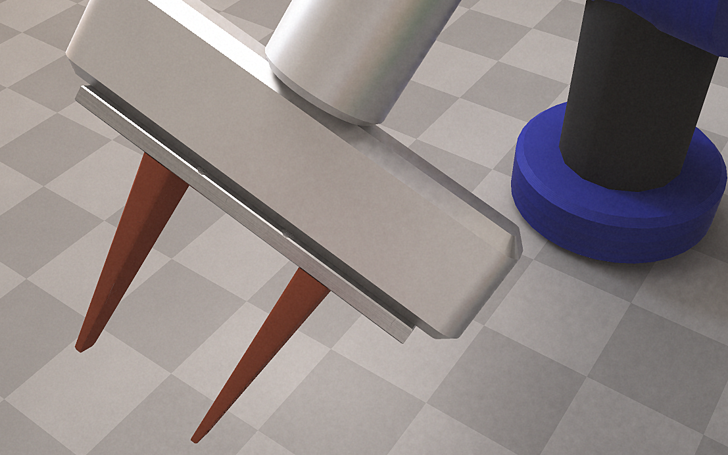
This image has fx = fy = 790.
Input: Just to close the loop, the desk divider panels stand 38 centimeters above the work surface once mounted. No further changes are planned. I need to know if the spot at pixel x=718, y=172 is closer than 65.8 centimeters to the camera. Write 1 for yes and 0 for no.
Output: 1
